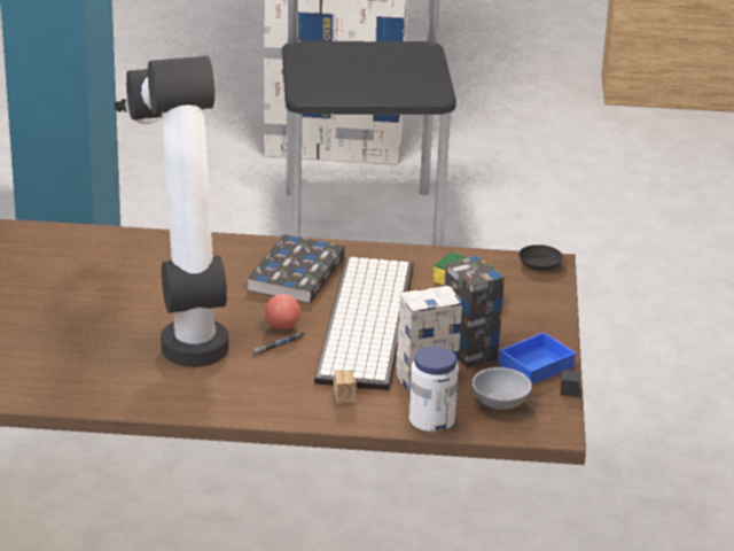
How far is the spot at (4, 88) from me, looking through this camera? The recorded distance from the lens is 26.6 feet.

You said it's 26.6 feet.

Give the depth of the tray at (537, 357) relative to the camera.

The camera is 15.1 feet from the tray at (537, 357).

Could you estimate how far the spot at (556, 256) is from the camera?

The camera is 16.5 feet from the spot at (556, 256).

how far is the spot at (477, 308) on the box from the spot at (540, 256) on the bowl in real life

2 feet

